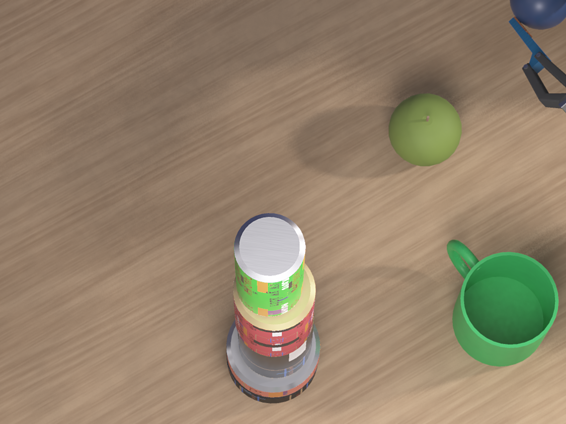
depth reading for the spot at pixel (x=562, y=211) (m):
2.13
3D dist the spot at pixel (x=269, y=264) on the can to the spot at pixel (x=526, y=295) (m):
0.51
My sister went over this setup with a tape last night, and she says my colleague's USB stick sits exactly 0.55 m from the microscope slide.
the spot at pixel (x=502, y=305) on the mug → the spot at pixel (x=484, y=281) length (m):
0.03
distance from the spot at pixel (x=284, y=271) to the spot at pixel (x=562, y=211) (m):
0.55
